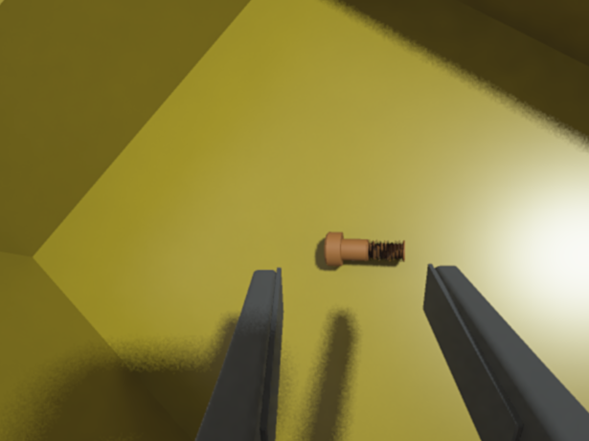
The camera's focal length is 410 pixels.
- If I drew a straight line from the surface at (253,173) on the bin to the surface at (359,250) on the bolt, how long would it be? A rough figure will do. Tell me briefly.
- It's about 6 cm.
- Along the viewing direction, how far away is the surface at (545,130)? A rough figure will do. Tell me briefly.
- It's about 15 cm away.
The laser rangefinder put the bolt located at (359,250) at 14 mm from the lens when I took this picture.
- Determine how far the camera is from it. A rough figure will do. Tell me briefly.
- Roughly 14 cm. The 14 mm figure must have the wrong number or unit.
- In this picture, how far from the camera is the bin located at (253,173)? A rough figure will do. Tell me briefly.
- Its depth is about 17 cm.
